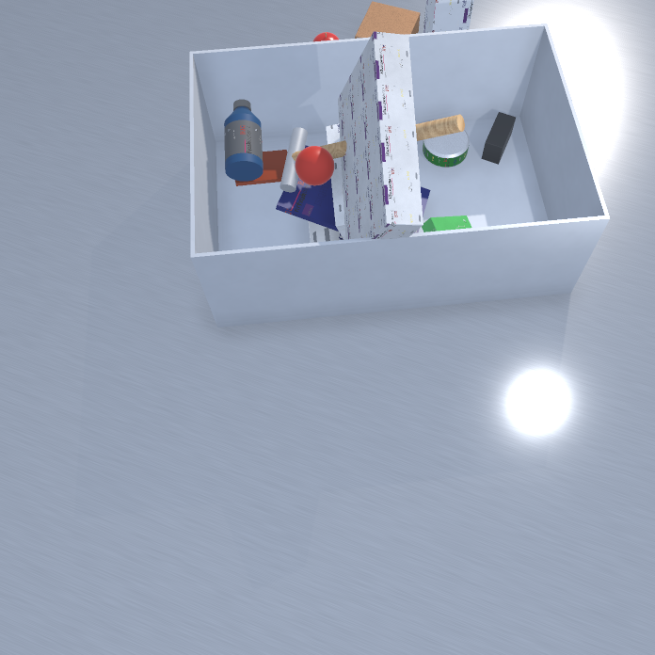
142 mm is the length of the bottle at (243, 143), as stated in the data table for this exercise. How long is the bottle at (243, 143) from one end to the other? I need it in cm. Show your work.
True size = 14.2 cm (from the question)
Answer: 14.2 cm
